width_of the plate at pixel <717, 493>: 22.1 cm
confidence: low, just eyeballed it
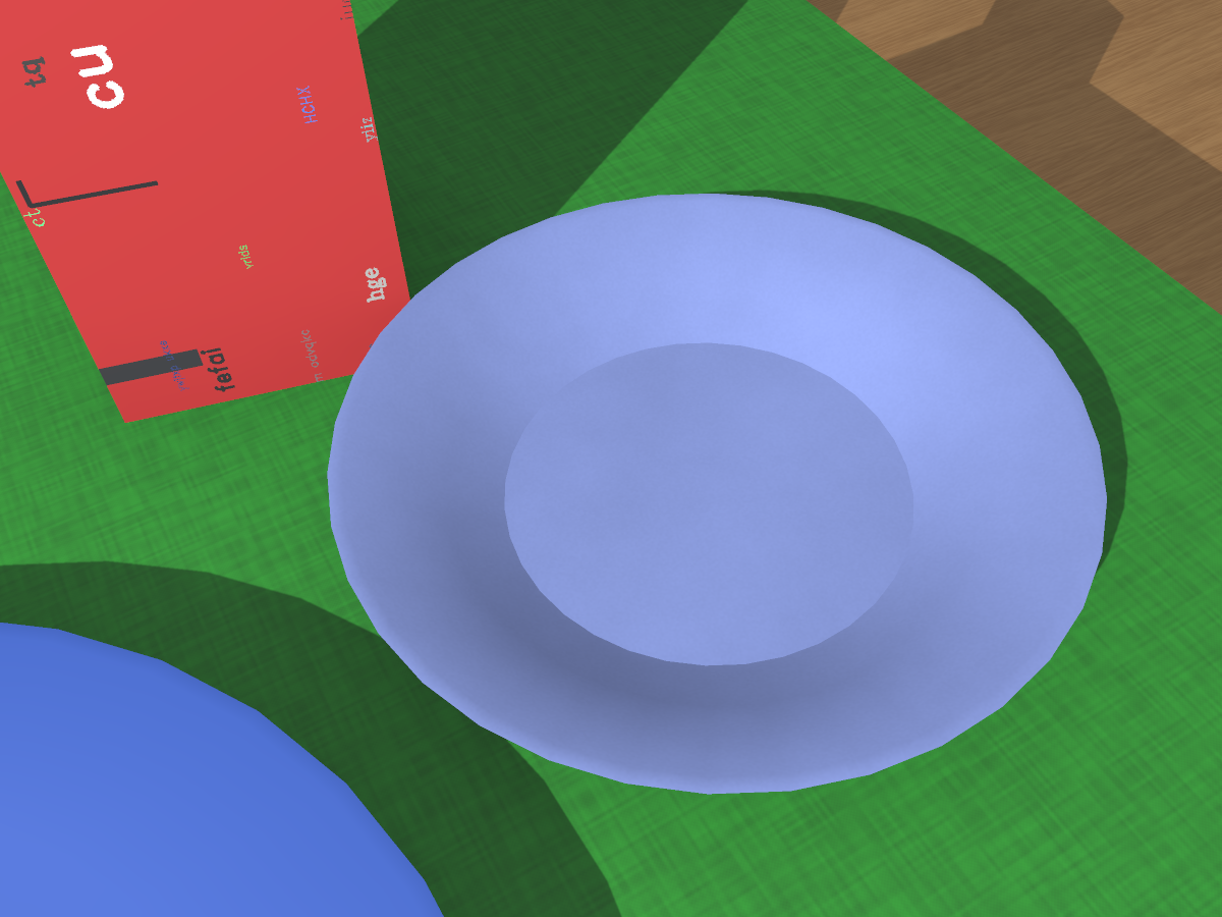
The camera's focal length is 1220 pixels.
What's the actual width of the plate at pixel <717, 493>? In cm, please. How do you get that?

Depth ≈ 24.7 cm
Opposite edges: (332, 443), (1102, 543)
Apparent span = √((1102 - 332)² + (543 - 443)²) = 776 px
Real span = depth · apparent span / focal length = 24.7 · 776 / 1220 = 15.7 cm
